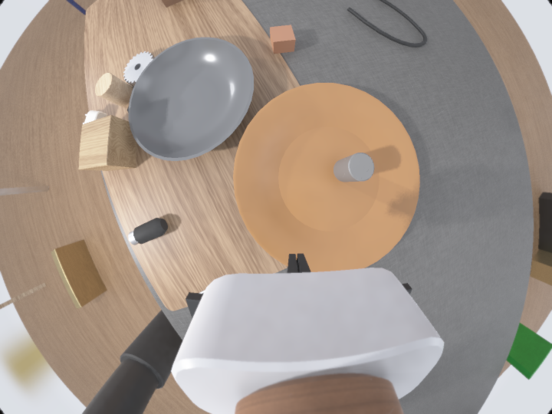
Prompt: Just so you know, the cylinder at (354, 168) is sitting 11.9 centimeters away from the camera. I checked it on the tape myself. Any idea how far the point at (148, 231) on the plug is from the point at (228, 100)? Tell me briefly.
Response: Straight line: 12.1 centimeters.

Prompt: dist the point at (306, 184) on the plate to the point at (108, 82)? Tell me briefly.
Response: It comes to 18.8 centimeters.

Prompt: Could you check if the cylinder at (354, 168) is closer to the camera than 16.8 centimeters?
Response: yes

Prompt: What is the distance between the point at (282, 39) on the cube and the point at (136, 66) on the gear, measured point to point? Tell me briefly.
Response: 13.4 centimeters

